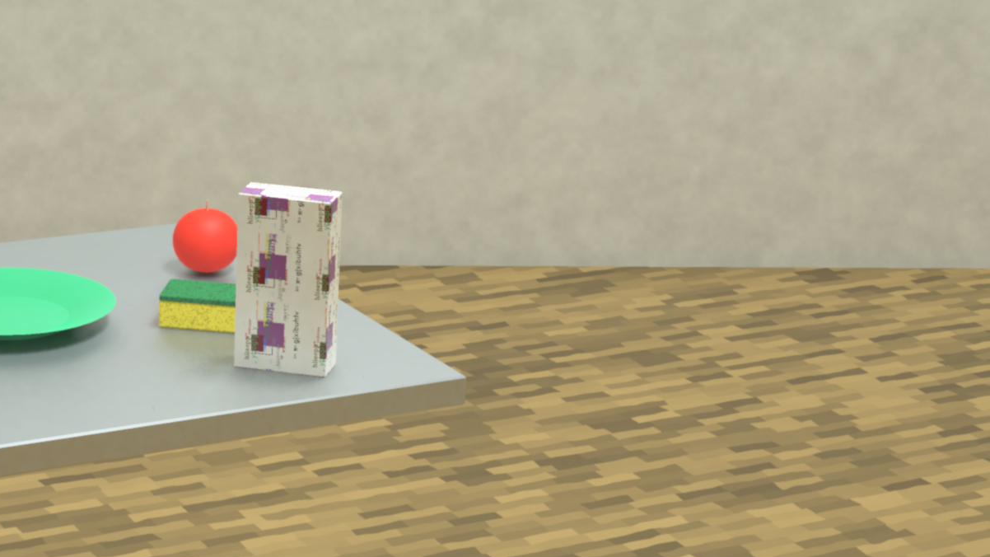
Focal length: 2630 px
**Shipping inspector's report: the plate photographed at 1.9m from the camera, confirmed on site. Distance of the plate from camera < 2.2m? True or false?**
True.

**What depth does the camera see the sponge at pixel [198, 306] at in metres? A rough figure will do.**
Approx. 1.9m.

